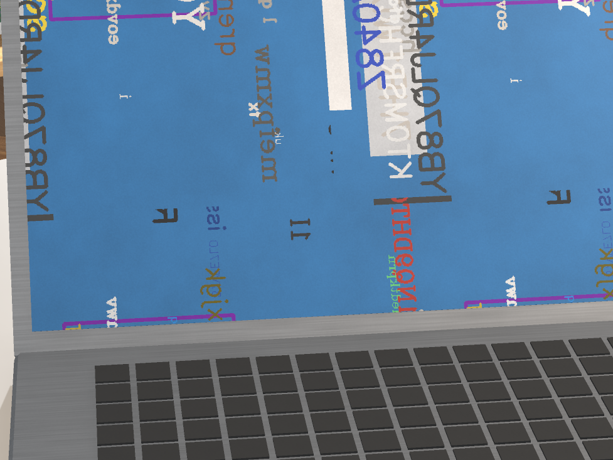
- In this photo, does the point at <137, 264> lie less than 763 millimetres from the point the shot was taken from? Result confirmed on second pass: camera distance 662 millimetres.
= Yes
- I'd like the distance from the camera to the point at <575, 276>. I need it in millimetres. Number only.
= 679
